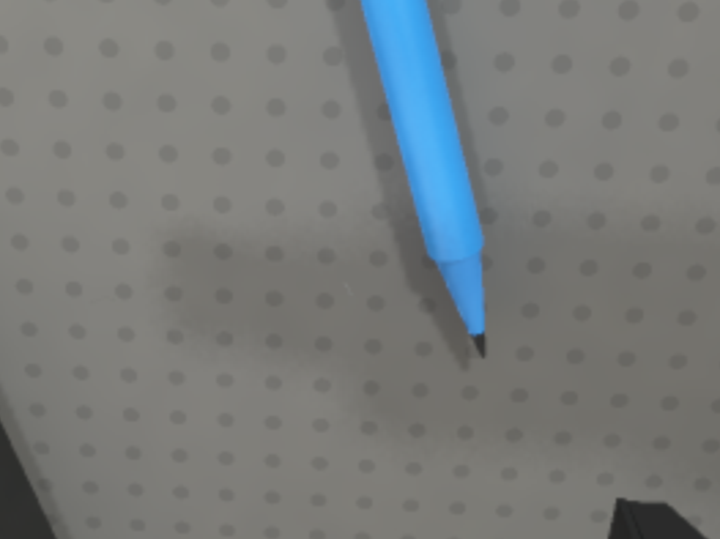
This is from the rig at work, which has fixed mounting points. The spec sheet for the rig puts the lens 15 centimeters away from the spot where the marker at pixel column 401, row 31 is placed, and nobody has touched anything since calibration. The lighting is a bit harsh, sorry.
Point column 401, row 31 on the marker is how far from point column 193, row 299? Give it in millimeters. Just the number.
62
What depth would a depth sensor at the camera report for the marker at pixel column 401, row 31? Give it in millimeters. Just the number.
150
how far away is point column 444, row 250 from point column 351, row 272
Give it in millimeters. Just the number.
19
